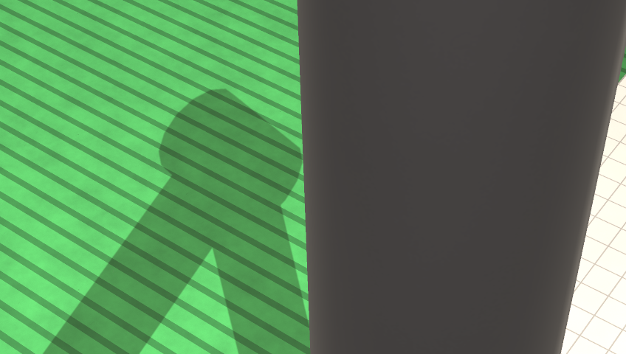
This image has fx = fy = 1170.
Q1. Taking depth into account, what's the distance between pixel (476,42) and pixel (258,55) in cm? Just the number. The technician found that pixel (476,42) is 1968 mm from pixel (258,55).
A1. 196.8

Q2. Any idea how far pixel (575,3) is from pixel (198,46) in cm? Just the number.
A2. 200.5

